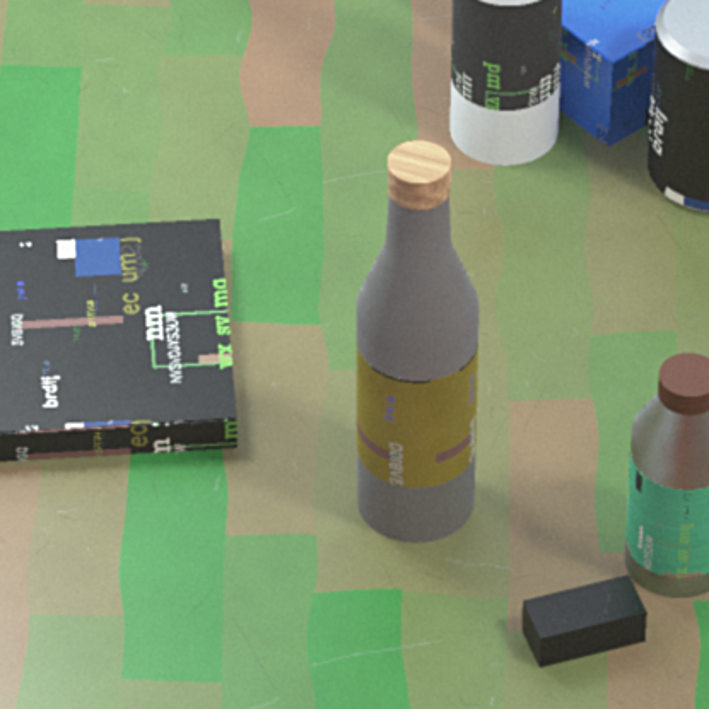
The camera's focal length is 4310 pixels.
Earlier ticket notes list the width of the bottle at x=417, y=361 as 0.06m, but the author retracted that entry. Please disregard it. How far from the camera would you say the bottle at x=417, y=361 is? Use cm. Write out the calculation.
Actual size ≈ 5.9 cm
Edge pixels: (356, 340), (477, 343)
Size in pixels = √((477 − 356)² + (343 − 340)²) = 121 px
Distance from the camera = focal length × actual size ÷ size in pixels = 4310 × 5.9 ÷ 121 = 210.2 cm
